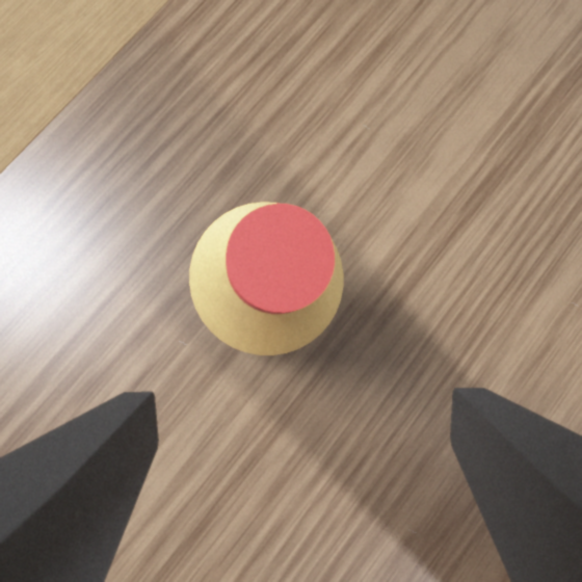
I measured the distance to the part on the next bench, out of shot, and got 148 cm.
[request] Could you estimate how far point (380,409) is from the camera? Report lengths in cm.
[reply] 29.9
